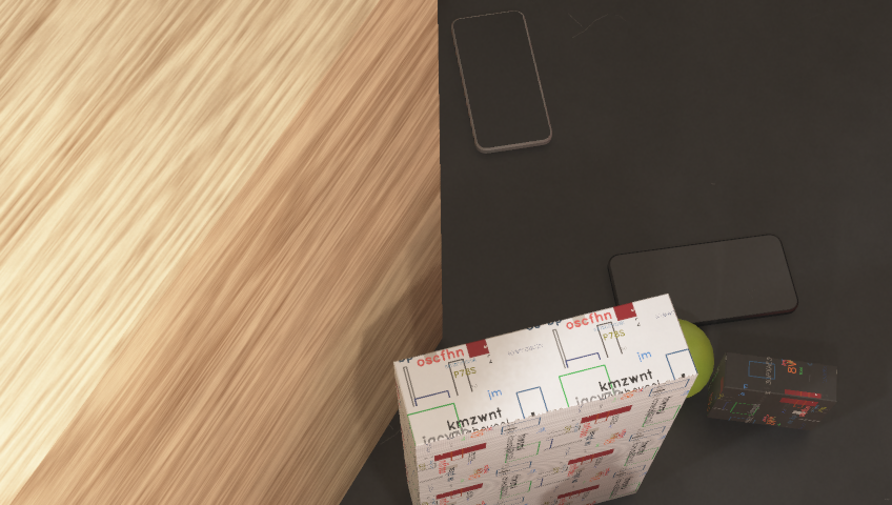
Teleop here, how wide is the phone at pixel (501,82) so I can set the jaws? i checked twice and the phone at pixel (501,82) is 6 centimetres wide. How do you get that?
Real span ≈ 6.0 cm, as given
Answer: 6.0 cm
